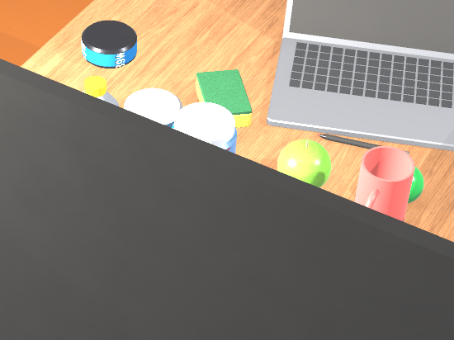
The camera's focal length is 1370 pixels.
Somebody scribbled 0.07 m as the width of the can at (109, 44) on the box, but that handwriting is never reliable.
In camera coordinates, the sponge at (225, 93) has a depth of 2 m.
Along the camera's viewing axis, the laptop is 2.09 m out.
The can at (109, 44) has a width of 0.08 m.
